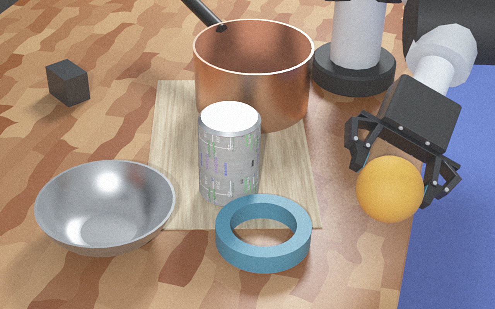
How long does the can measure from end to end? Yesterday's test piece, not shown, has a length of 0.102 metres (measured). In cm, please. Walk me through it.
Depth ≈ 88.9 cm
Edge pixels: (229, 101), (229, 202)
Apparent size = 202 − 101 = 101 px
Focal length ≈ 750 px
Physical size = depth × apparent size ÷ focal length = 88.9 × 101 ÷ 750 = 12.0 cm
